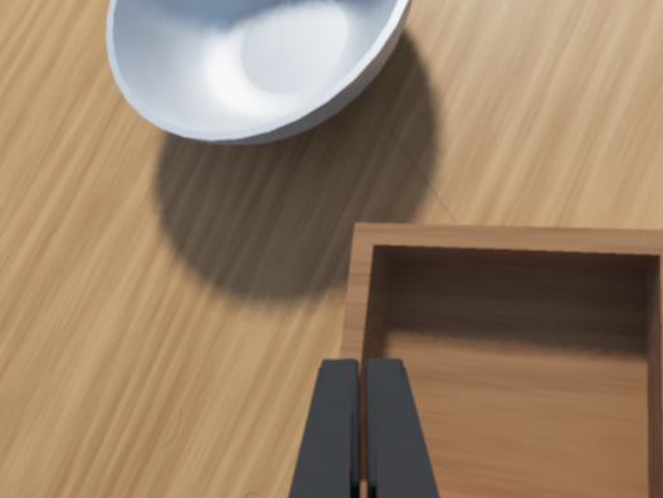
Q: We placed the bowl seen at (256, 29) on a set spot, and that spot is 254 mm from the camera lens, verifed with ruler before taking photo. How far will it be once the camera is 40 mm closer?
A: It works out to 214 mm.
